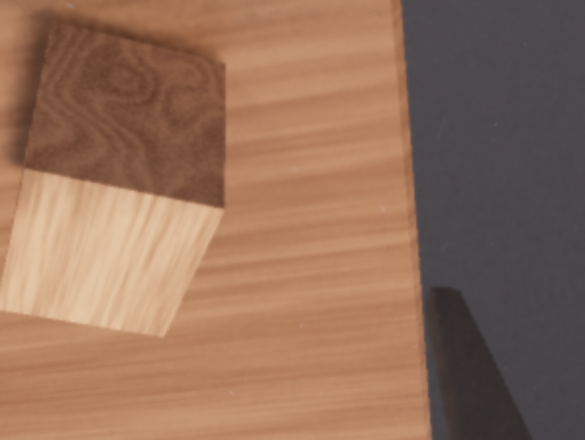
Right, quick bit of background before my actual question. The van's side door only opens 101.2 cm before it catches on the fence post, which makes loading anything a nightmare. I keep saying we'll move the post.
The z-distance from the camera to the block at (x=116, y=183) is 15.9 cm.
